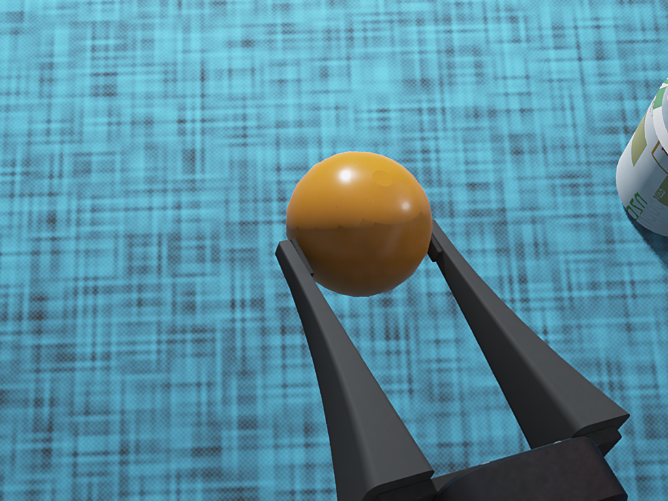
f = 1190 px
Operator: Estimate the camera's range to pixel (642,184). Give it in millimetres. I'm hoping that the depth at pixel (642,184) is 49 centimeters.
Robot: 644 mm.
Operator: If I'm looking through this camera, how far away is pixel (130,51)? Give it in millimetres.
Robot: 716 mm.
